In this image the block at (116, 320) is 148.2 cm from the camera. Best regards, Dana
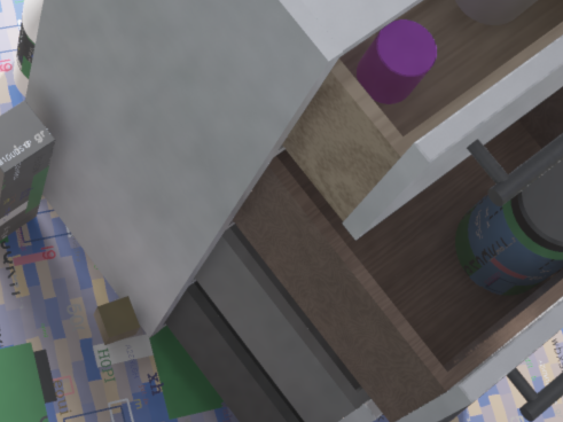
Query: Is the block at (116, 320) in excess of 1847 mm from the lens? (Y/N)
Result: N.
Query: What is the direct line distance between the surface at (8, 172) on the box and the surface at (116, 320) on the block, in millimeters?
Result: I get 242 mm.
